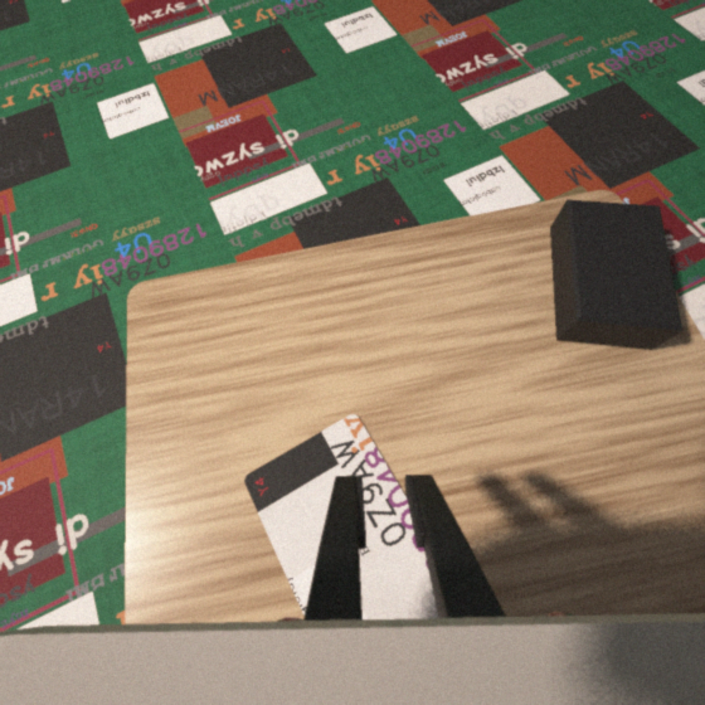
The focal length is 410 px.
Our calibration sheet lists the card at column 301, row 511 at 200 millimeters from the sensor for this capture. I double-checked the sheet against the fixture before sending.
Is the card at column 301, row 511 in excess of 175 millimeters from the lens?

yes

